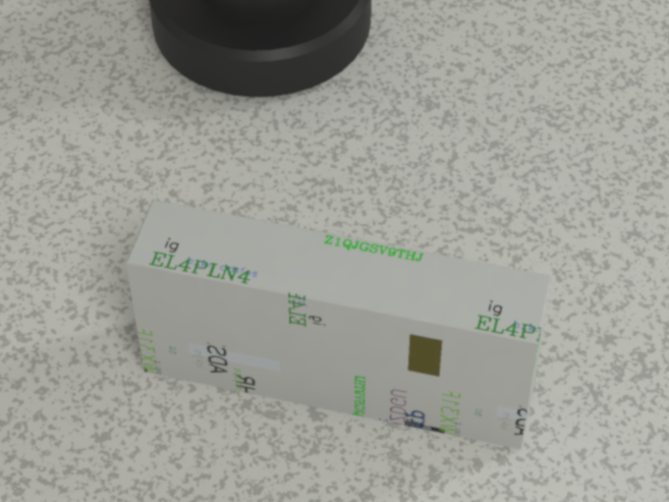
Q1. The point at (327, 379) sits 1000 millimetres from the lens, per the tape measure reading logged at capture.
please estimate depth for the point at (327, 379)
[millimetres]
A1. No need to estimate: it's 1000 millimetres.

